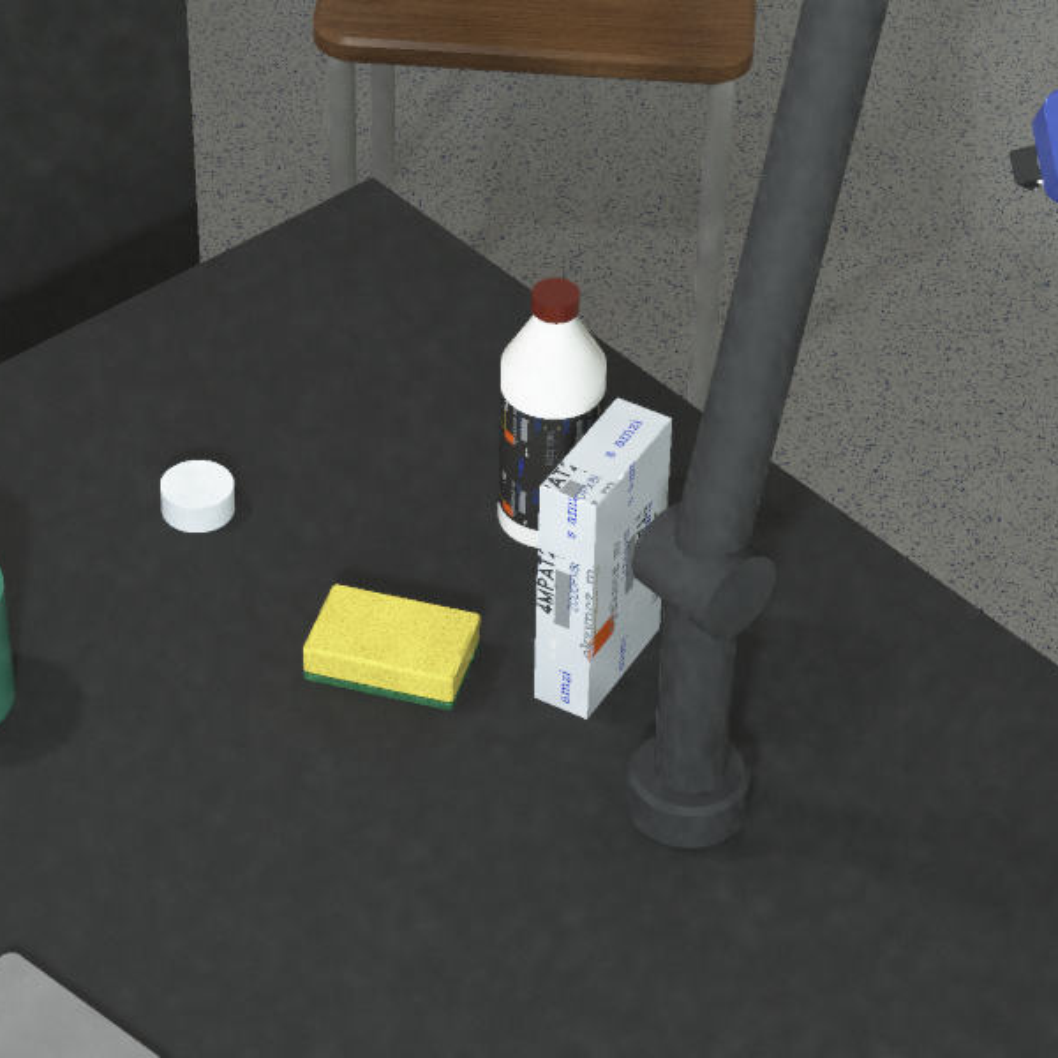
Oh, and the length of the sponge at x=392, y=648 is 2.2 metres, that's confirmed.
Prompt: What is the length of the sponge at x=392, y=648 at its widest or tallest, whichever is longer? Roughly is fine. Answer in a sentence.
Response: It looks closer to 0.1 metres, so I'd double-check that 2.2 metres.

